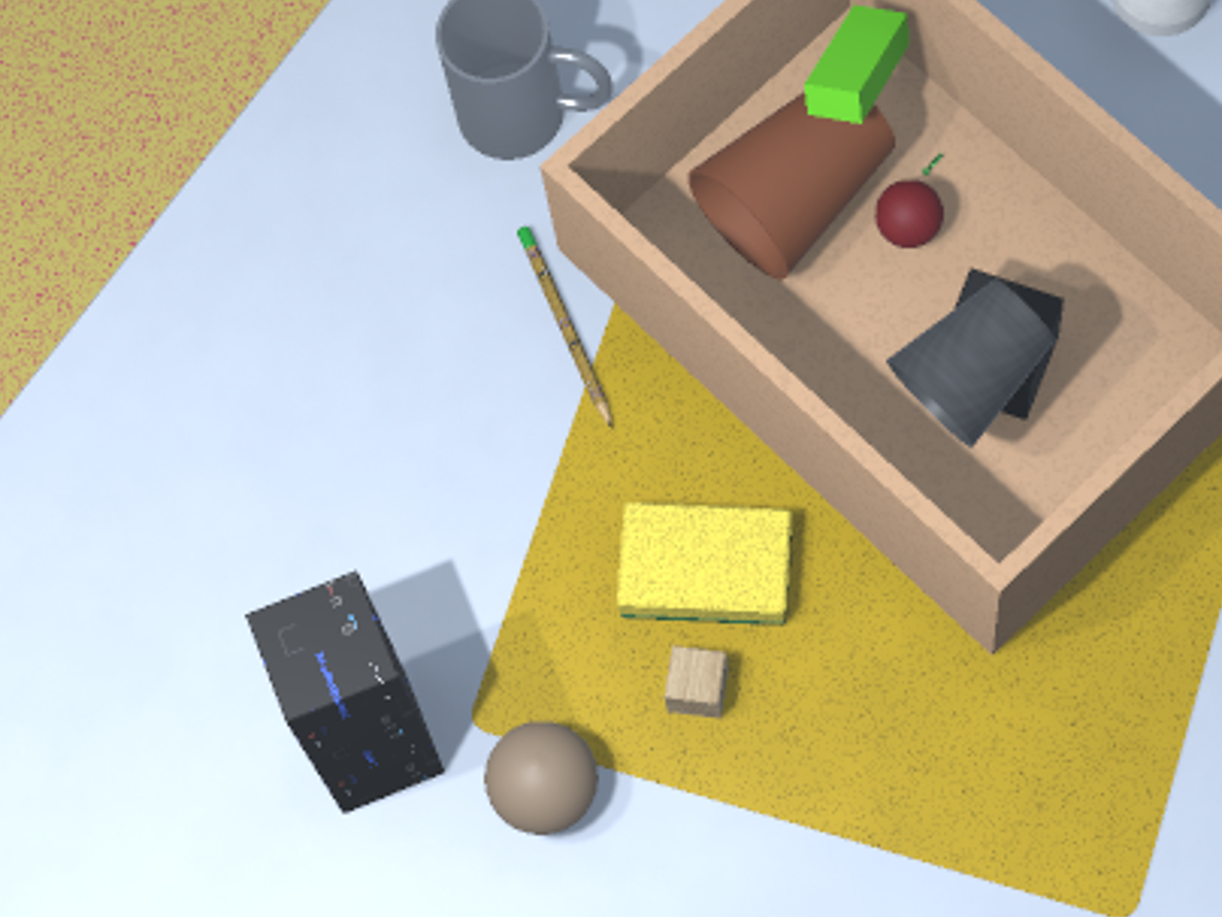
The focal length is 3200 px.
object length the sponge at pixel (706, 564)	0.1 m
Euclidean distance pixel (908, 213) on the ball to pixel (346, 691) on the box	0.49 m
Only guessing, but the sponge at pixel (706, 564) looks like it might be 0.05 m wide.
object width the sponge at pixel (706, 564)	0.07 m
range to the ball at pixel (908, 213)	1.96 m
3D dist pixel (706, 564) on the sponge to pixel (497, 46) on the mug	0.38 m
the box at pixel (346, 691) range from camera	1.72 m
